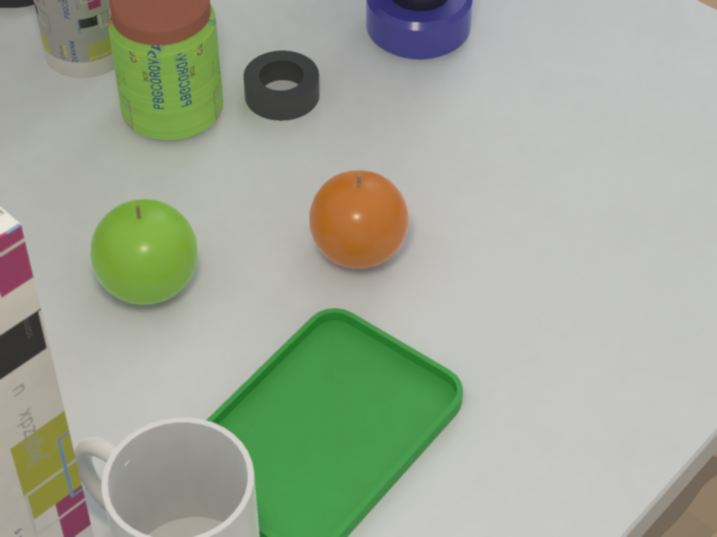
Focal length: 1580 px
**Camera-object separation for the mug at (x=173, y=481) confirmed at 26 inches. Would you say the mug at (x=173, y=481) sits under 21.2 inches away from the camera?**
Nope

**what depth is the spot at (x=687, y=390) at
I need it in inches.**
28.8 inches.

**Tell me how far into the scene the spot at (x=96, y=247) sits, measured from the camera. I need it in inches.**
It's 29.2 inches away.

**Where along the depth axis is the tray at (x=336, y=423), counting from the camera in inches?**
28.2 inches from the camera.

